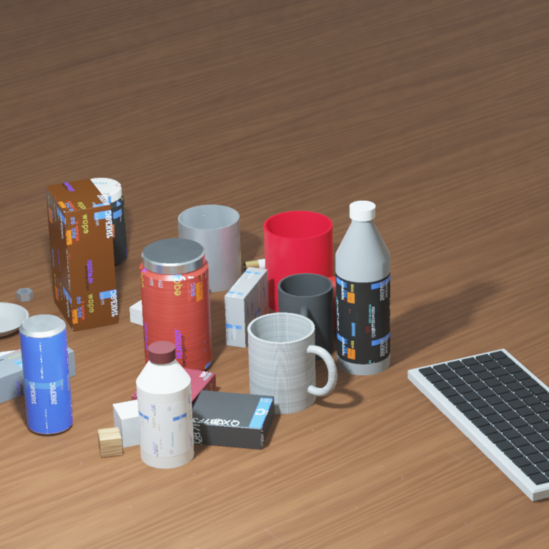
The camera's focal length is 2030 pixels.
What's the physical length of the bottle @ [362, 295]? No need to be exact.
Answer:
Approx. 0.2 metres.
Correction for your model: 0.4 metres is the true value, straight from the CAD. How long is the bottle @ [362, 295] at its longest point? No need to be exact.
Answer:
0.4 metres.
